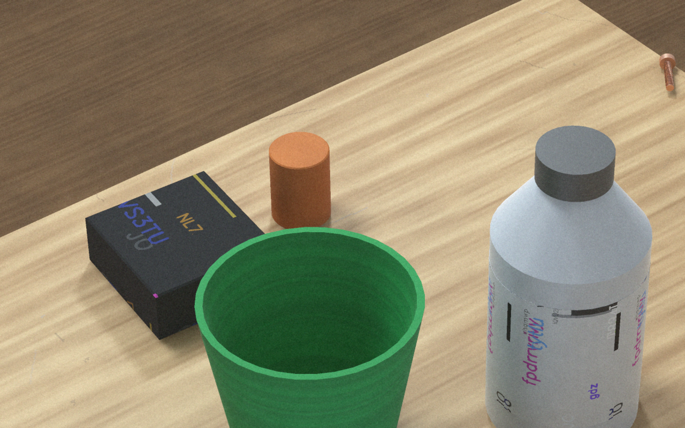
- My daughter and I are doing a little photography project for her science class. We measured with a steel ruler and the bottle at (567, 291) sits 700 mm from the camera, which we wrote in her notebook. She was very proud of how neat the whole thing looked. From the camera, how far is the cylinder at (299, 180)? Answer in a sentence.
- The cylinder at (299, 180) has a depth from the camera of 812 mm.
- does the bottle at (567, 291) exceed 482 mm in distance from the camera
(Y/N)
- Y
